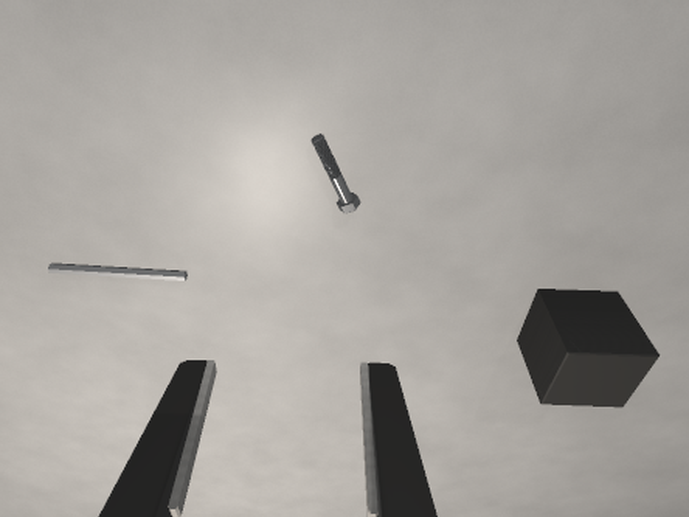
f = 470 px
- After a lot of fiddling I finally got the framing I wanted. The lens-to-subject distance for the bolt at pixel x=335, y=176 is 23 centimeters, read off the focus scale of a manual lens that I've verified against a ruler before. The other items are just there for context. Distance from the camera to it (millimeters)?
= 230
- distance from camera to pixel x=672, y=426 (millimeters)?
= 395
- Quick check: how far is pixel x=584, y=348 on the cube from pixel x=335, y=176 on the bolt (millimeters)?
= 161
